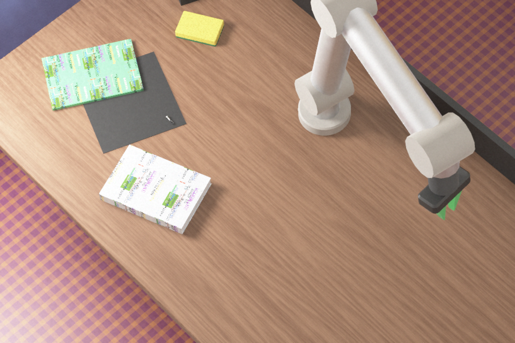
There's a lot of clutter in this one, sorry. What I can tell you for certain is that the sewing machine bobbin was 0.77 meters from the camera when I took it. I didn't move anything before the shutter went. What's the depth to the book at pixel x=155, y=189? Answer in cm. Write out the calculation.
True span: about 24.0 cm
Opposite edges: (113, 171), (198, 206)
Span in the image = sqrt((198 - 113)^2 + (206 - 171)^2) = 92 px
Focal length: about 1550 px
Distance from the camera = focal length * true span / span in the image = 1550 * 24.0 / 92 = 404.3 cm
